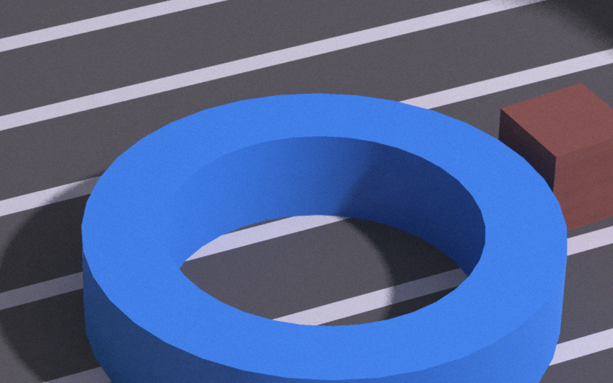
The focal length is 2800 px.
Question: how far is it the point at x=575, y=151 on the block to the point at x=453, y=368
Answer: 8.9 cm

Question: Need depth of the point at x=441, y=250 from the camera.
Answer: 69.2 cm

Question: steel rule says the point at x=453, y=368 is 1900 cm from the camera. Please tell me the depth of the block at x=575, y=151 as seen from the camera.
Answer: 68.6 cm

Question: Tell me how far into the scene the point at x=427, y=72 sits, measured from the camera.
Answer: 75.9 cm

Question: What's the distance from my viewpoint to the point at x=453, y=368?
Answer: Roughly 62 cm. The 1900 cm figure must have the wrong number or unit.

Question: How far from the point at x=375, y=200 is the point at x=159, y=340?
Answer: 9.5 cm

